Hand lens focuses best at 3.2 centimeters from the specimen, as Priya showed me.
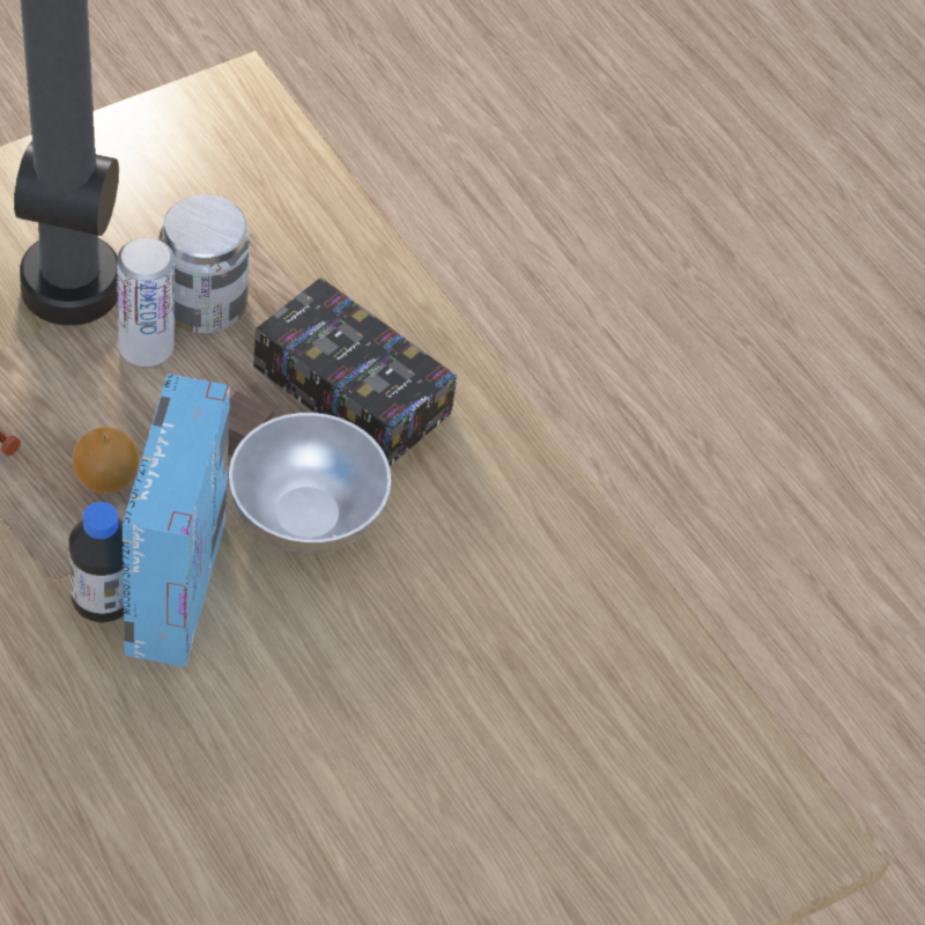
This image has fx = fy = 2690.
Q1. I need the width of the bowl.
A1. 15 centimeters

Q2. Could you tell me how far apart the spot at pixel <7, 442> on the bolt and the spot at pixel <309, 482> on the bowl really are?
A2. 28 centimeters

